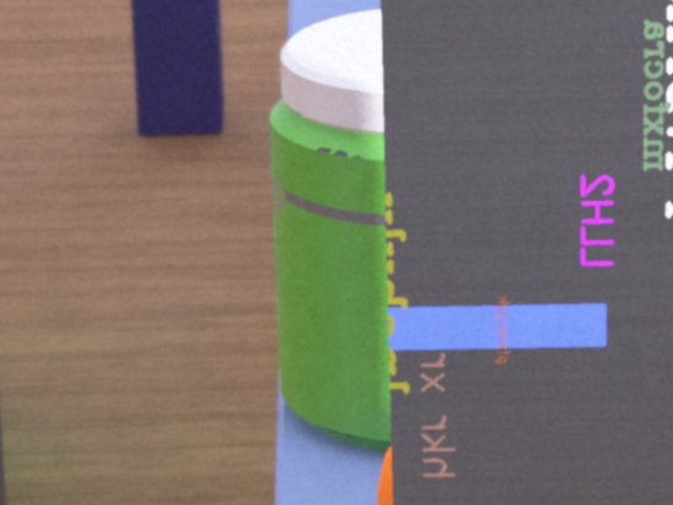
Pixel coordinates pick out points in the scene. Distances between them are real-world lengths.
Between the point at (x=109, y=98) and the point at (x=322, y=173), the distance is 3330 millimetres.
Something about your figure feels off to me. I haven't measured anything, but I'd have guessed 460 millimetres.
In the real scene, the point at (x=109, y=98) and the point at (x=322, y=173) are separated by 3330 millimetres, point to point.
